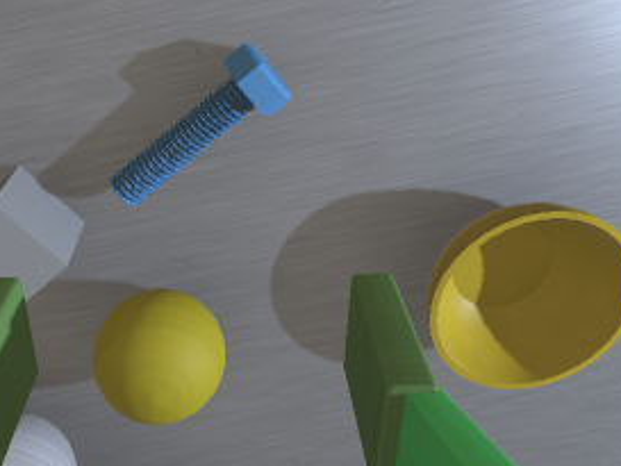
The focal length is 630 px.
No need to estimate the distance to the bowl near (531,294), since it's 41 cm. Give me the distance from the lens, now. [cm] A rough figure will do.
It's 41 cm away.
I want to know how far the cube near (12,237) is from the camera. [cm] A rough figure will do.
That's 29 cm.
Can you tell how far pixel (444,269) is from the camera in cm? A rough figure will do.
The depth is 34 cm.
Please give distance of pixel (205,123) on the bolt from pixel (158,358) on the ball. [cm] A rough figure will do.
It comes to 12 cm.
